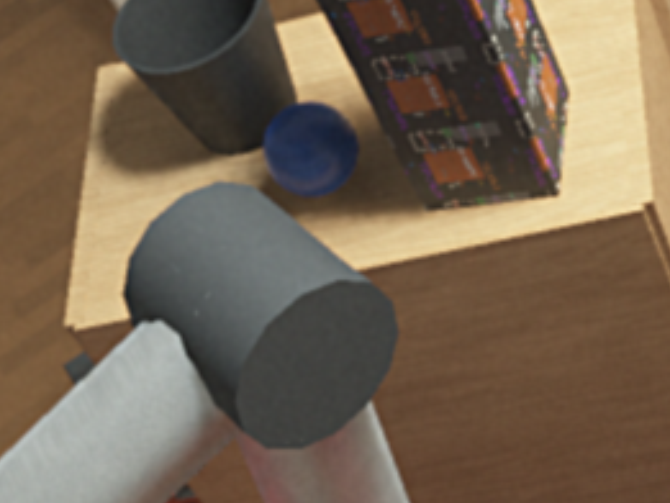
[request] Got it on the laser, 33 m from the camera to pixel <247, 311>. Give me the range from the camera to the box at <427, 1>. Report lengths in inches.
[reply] 37.5 in
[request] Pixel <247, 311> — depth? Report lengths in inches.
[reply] It looks closer to 33.4 in, so I'd double-check that 33 m.
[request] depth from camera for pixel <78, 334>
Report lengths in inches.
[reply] 44.2 in
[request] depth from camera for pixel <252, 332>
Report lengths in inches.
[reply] 33.2 in
